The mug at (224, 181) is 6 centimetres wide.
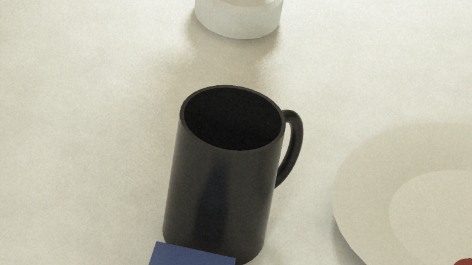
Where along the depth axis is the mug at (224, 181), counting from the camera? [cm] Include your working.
True size ≈ 6.0 cm (given)
Edges: (173, 153), (273, 189)
Size in pixels = √((273 - 173)² + (189 - 153)²) = 106 px
Focal length ≈ 2220 px
Depth = focal length × true size / size in pixels = 2220 × 6.0 / 106 = 125.7 cm
